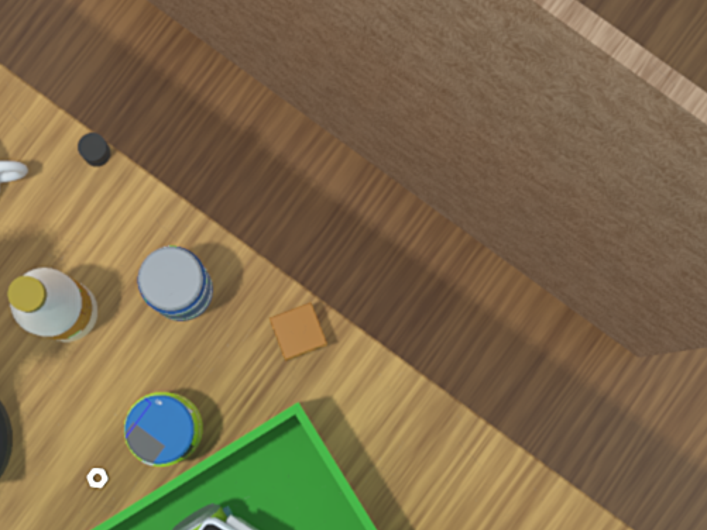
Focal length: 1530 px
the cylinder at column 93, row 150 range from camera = 1.47 m
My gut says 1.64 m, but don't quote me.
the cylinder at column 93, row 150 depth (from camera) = 1.47 m
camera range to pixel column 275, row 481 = 1.48 m
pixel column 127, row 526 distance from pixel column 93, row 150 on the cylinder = 0.36 m
